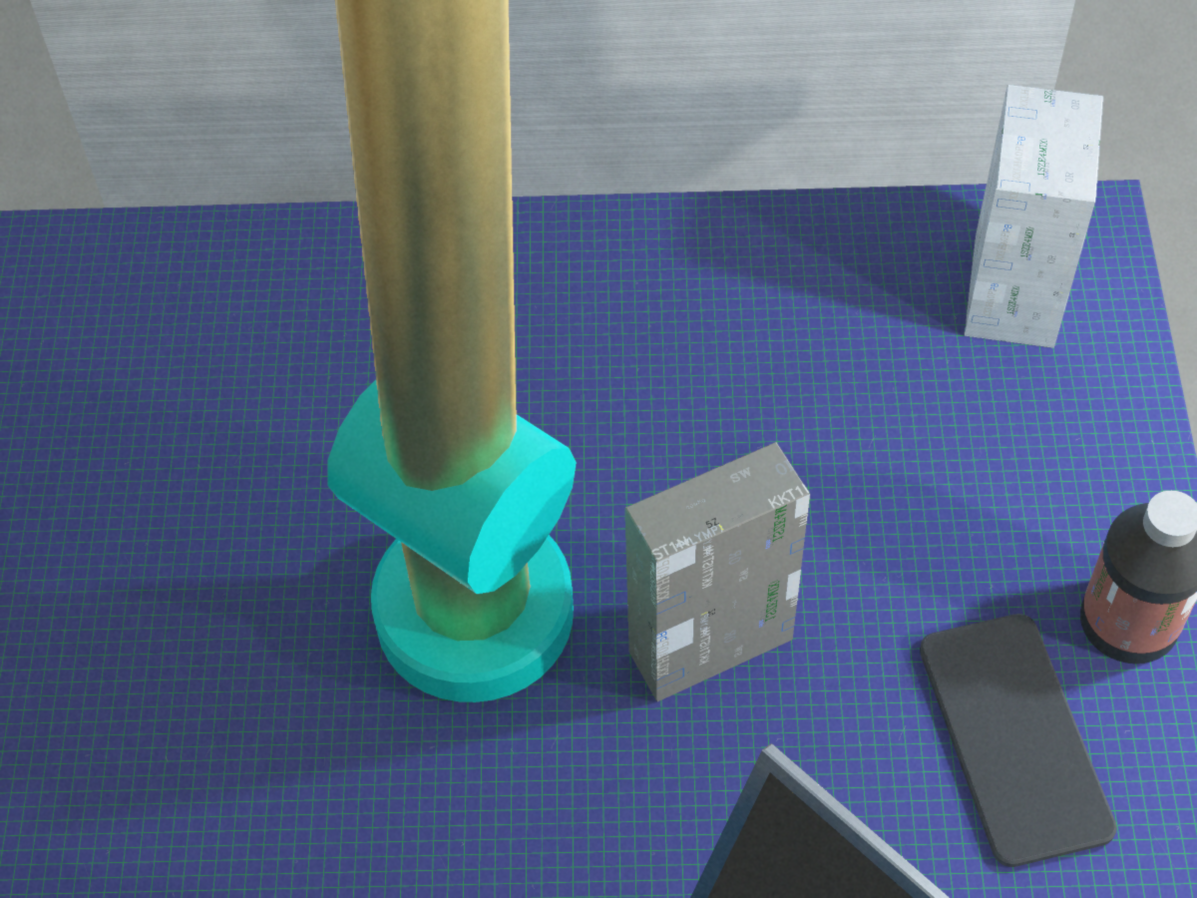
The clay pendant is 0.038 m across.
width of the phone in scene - 0.076 m
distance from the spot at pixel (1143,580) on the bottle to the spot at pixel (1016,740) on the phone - 0.125 m
